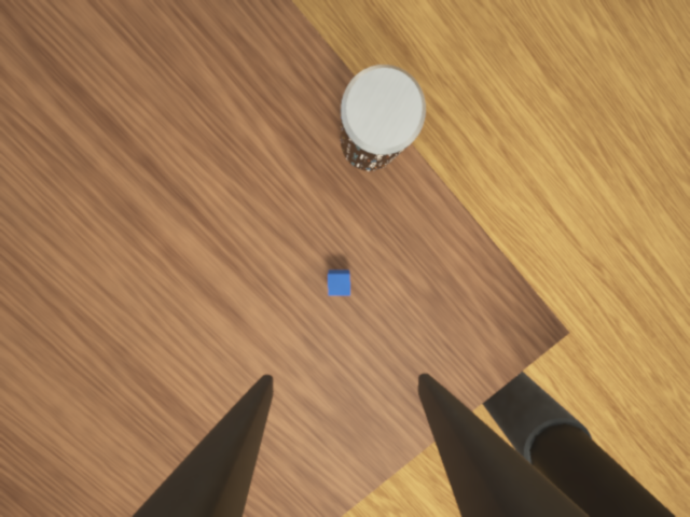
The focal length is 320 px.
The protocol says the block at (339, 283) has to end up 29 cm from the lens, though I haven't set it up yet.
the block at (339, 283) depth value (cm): 36.3
